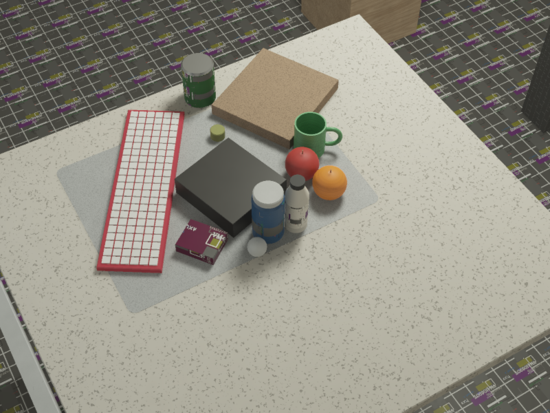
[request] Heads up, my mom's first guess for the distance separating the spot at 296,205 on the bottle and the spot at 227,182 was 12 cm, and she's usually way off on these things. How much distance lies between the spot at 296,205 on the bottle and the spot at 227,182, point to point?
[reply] 18 cm
